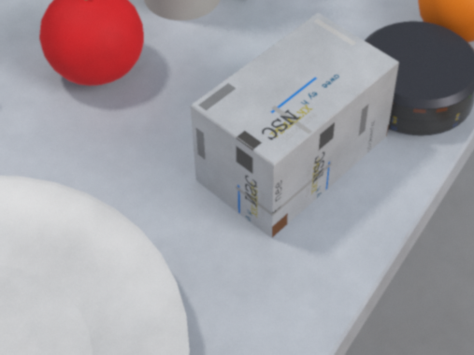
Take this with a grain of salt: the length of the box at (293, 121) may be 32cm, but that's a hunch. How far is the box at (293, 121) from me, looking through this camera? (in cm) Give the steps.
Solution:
Physical size ≈ 13.6 cm
Endpoints: (210, 190), (372, 46)
Size in pixels = √((372 − 210)² + (190 − 46)²) = 217 px
Focal length ≈ 910 px
Depth = focal length × physical size / size in pixels = 910 × 13.6 / 217 = 57.0 cm
